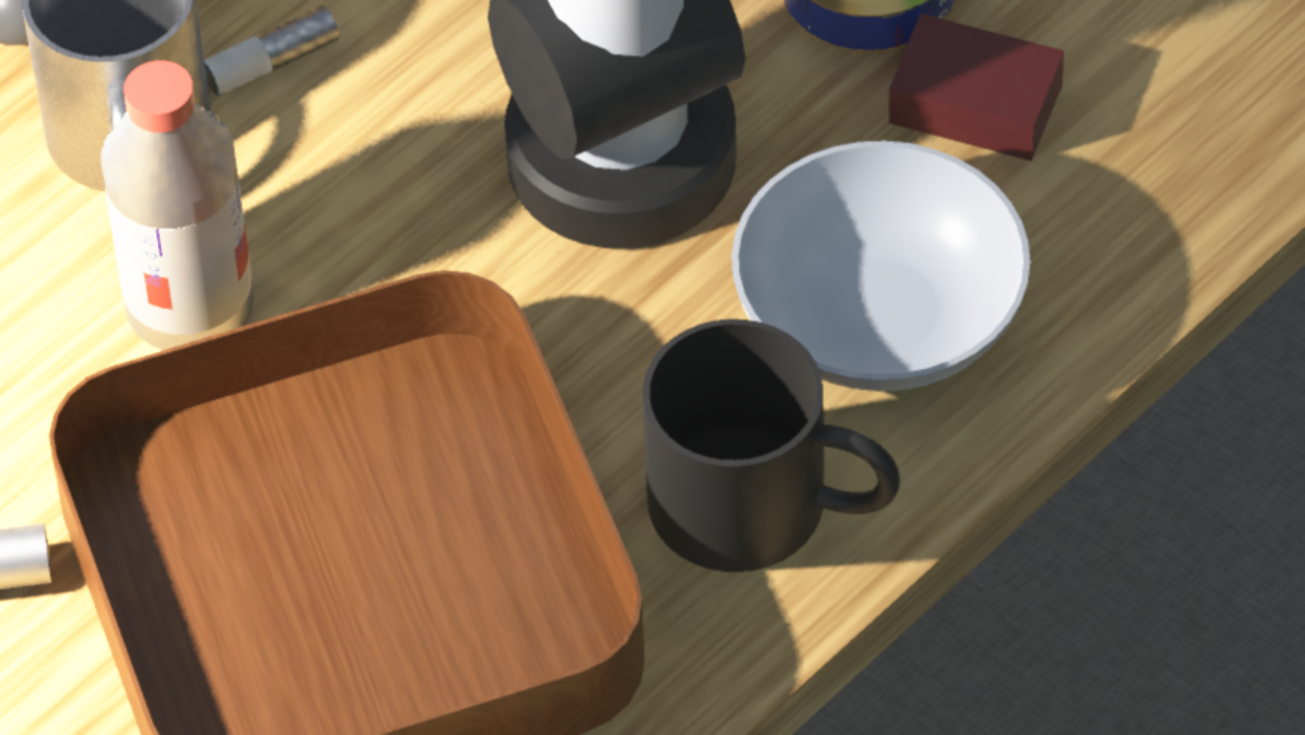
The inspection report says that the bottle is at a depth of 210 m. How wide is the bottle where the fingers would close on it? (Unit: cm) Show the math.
210 m can't be right, so I'll go by the picture.
Depth ~ 262.5 cm
Opposite edges: (110, 213), (240, 193)
Span in the image = sqrt((240 - 110)**2 + (213 - 193)**2) = 132 px
Focal length ~ 5900 px
Actual span = depth * span in the image / focal length = 262.5 * 132 / 5900 = 5.9 cm
